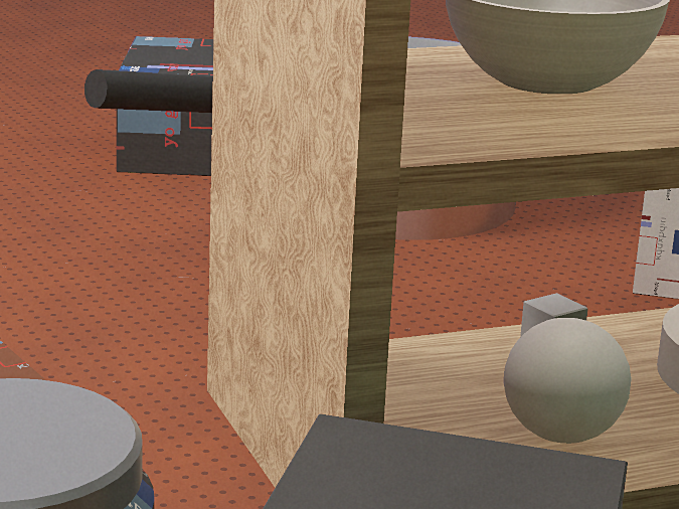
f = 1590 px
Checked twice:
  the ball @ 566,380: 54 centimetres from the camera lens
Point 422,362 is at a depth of 62.3 centimetres.
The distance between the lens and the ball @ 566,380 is 54 centimetres.
